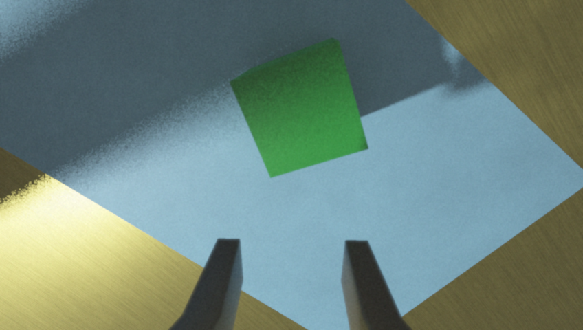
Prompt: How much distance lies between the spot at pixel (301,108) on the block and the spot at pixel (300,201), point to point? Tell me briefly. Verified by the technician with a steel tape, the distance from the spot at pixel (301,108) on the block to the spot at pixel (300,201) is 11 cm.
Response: According to the information above, 11 cm.

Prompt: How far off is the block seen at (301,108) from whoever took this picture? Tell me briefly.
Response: 16 cm.

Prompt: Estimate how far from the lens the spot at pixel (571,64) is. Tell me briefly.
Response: Depth: 19.6 cm.

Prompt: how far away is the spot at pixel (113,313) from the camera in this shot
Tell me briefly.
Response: Depth: 32.6 cm.

